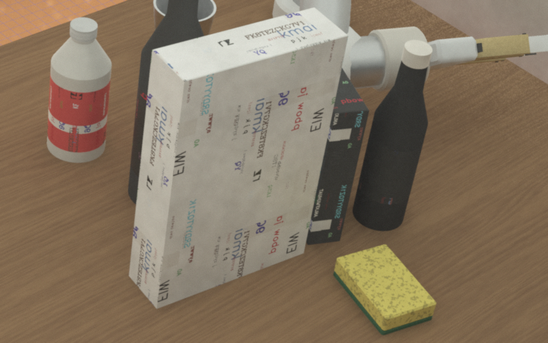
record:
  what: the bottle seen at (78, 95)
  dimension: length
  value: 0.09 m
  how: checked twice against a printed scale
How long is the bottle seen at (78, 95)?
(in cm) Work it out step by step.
Actual size = 9.0 cm (as stated)
Answer: 9.0 cm
